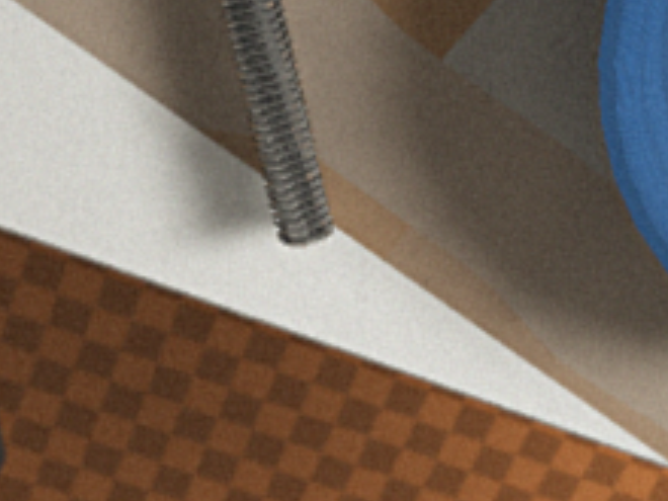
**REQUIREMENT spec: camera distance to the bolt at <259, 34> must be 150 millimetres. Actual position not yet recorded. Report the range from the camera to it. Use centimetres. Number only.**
26.7

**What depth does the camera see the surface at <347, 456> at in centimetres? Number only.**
105.1

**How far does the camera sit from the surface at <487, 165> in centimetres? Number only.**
28.9

